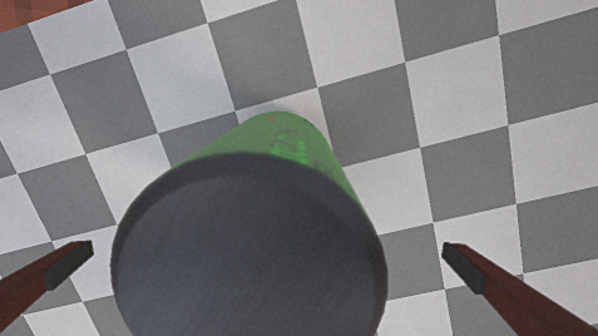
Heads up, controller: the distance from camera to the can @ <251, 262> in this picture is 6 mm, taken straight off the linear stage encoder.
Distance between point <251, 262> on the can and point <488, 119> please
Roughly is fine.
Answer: That's roughly 17 centimetres.
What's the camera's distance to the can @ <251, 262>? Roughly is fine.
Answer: Roughly 6 centimetres. The 6 mm figure must have the wrong number or unit.
